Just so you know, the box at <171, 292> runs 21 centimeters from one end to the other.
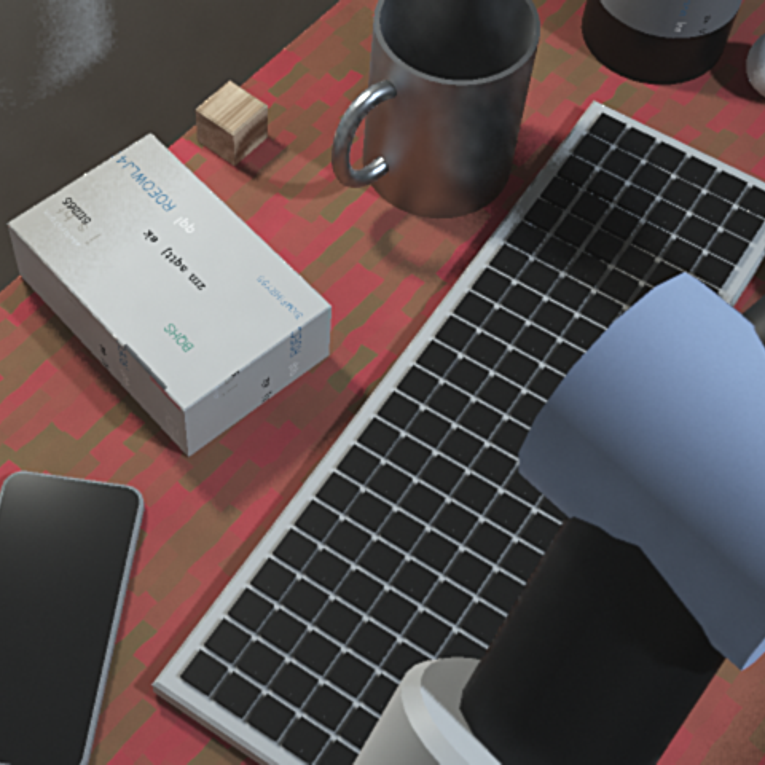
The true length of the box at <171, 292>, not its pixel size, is 21 centimeters.
